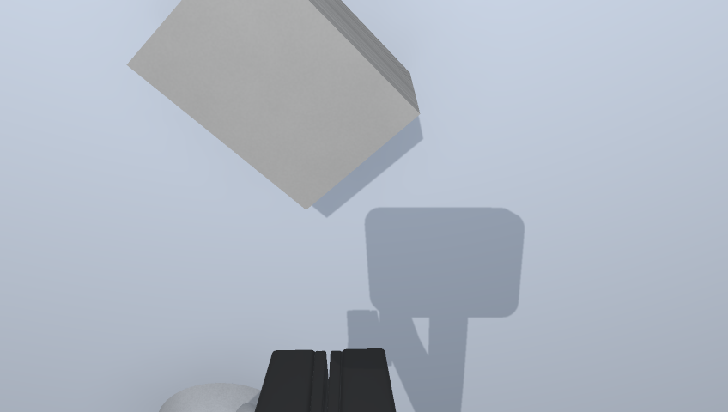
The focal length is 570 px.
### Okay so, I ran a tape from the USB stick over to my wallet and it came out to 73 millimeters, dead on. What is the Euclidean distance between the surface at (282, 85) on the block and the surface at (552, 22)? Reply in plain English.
About 94 millimeters apart.

